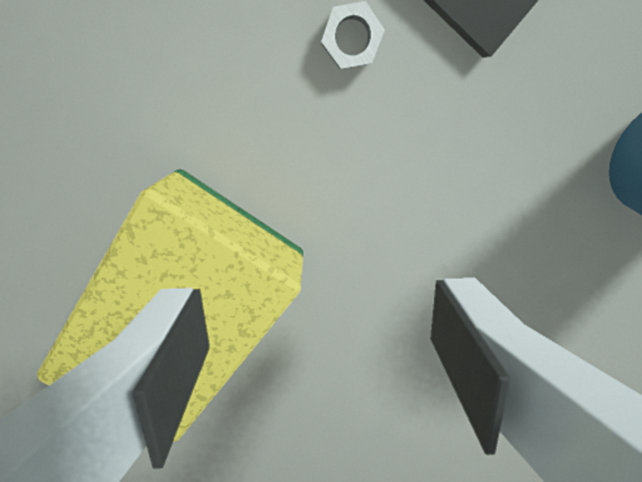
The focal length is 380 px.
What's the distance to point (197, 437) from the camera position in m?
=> 0.22 m.
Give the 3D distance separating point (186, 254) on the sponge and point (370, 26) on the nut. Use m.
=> 0.102 m.
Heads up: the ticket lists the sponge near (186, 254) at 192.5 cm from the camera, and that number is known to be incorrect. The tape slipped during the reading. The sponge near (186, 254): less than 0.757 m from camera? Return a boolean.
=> True
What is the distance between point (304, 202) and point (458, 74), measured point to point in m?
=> 0.079 m.
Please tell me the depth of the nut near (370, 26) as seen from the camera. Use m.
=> 0.132 m.
